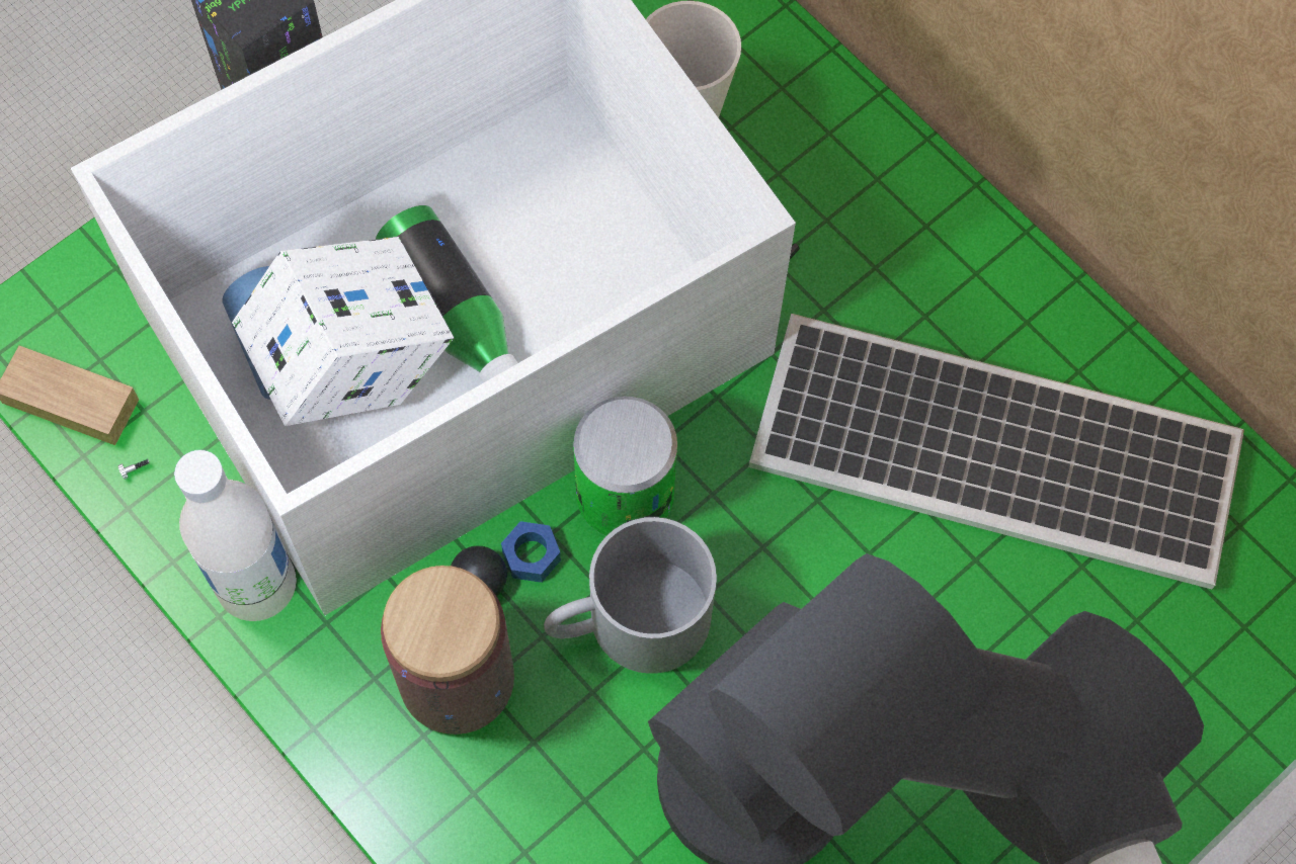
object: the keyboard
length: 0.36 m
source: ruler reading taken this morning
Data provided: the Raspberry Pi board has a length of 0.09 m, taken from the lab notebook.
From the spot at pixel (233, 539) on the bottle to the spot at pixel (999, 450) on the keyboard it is 0.58 m.
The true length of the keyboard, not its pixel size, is 0.36 m.
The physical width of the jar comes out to 0.08 m.
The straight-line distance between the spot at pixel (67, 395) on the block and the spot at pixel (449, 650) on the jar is 0.41 m.
